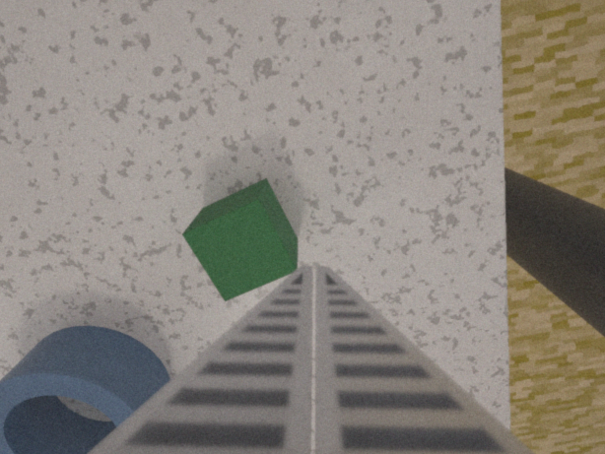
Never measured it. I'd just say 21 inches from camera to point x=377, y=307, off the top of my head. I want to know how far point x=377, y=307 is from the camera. 10.5 inches
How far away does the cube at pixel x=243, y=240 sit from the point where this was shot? 7.8 inches
